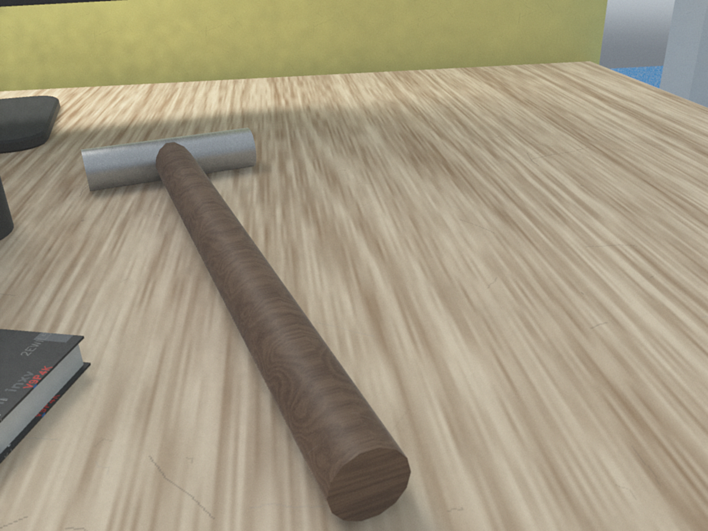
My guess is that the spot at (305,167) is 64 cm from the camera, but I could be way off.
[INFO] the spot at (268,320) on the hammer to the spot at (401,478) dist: 7.9 cm.
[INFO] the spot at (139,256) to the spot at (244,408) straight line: 14.5 cm.
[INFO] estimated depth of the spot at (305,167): 46.8 cm.
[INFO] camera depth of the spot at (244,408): 23.3 cm.
